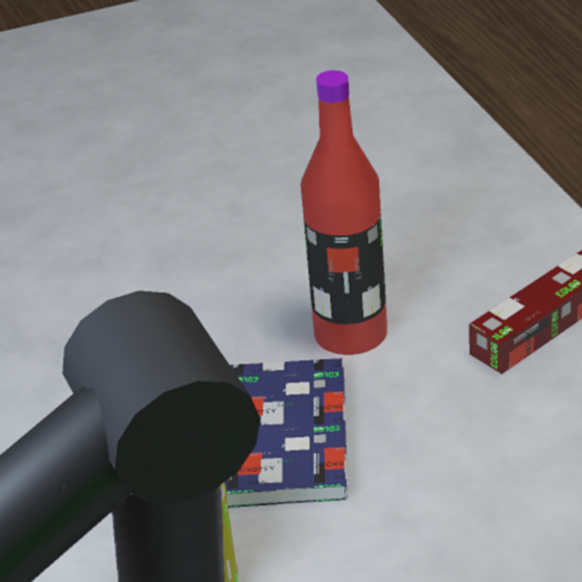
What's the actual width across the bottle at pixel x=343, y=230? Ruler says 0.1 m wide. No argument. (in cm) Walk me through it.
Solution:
Real size = 10.0 cm (from the question)
No estimate is needed, so the answer is 10.0 cm.
